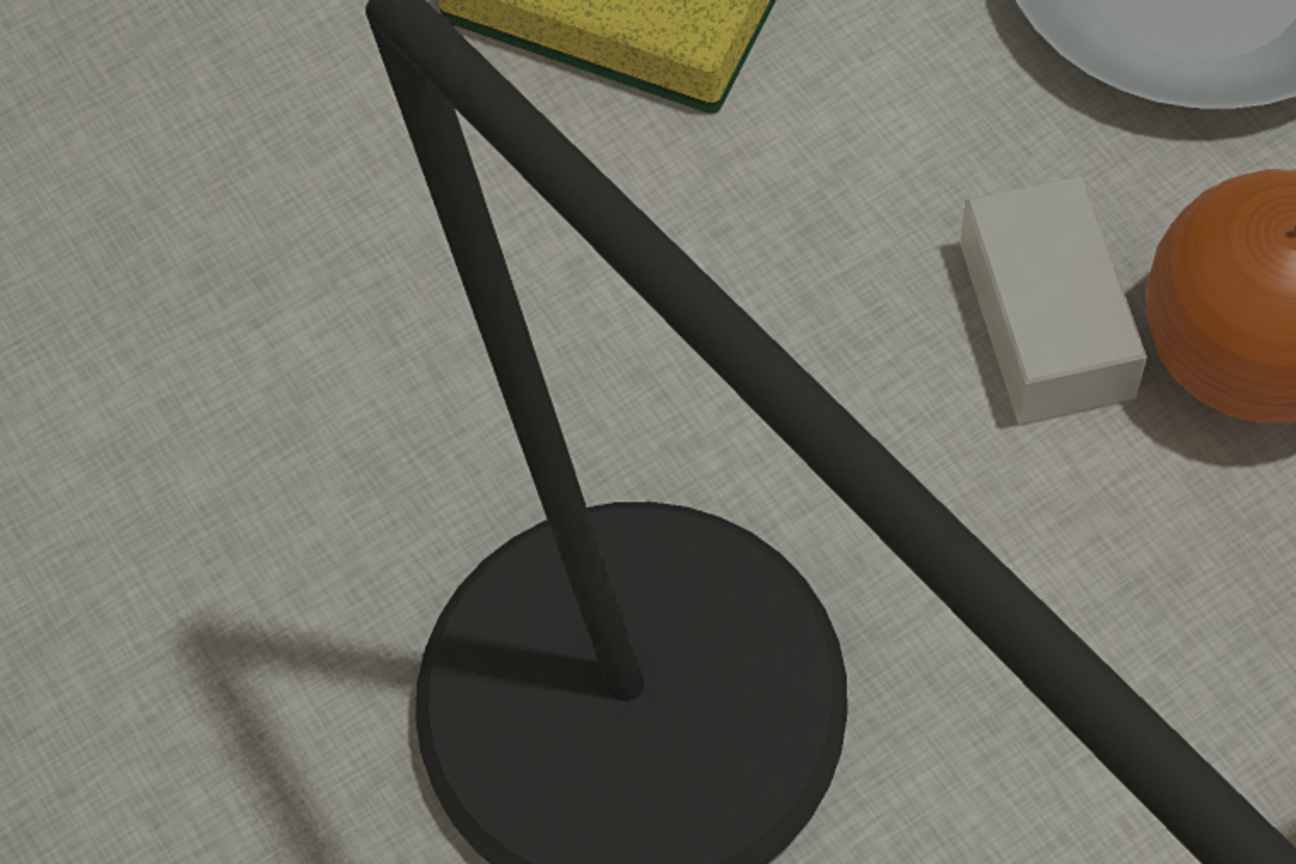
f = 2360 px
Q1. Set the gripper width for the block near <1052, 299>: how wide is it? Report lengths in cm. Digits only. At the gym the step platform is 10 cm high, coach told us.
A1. 4.7

